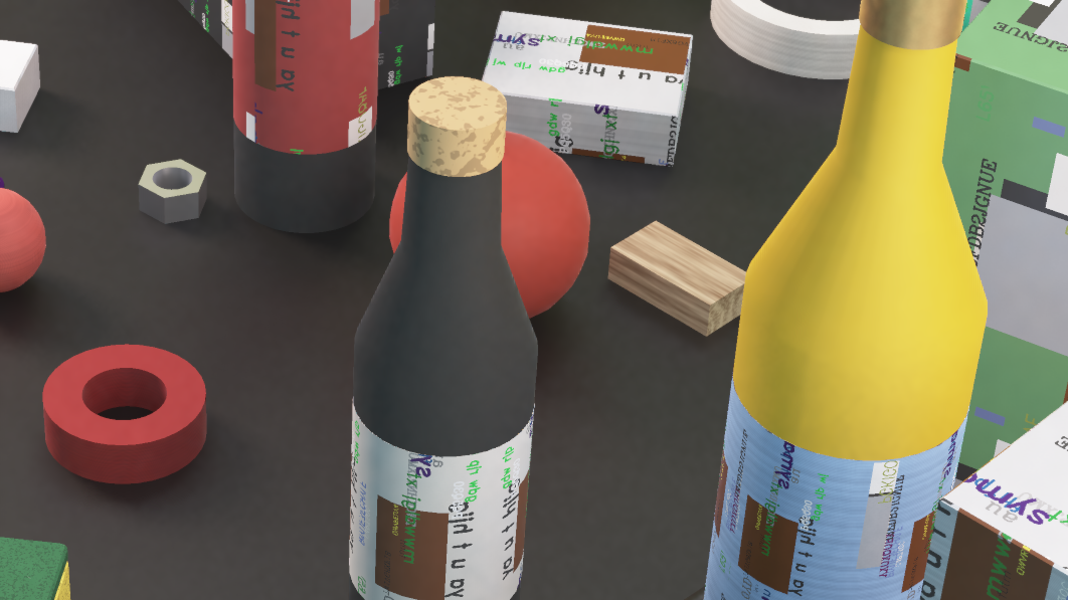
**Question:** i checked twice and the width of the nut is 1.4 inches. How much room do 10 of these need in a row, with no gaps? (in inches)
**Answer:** 14 inches.

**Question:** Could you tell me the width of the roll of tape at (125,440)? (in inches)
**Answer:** 3 inches.

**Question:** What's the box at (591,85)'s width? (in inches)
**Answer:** 4.5 inches.

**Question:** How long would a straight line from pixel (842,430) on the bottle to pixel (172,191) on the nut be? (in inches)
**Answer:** 21.5 inches.

